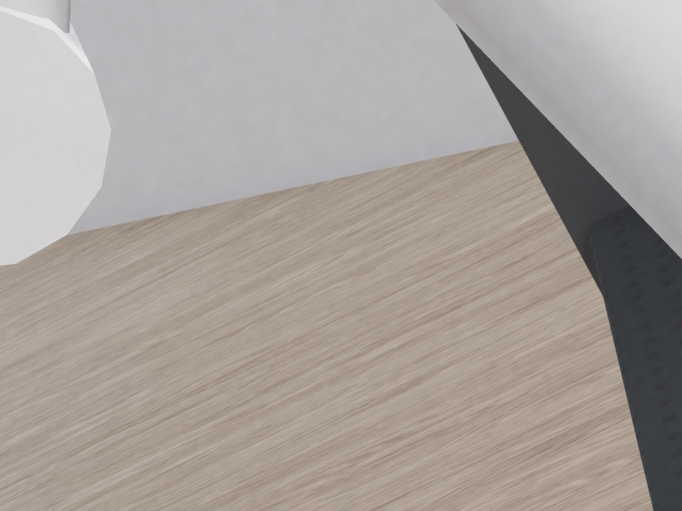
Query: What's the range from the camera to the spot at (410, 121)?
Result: 4717 millimetres.
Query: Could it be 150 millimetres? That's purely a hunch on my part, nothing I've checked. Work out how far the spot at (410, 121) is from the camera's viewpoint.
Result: 4717 millimetres.
